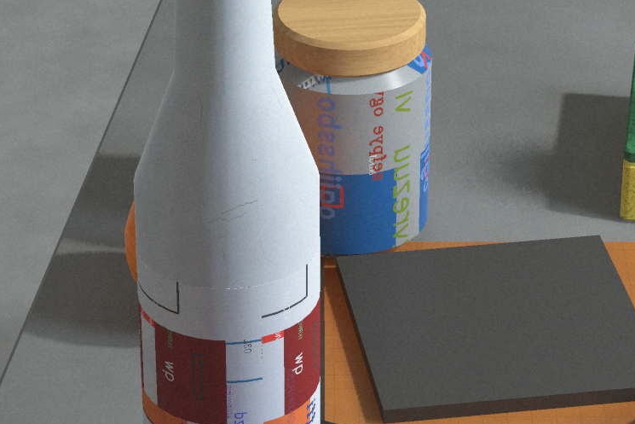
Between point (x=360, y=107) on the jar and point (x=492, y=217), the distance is 102 millimeters.
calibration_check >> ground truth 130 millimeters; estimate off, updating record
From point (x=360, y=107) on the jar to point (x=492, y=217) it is 130 millimeters.
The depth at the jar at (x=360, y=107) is 1312 millimeters.
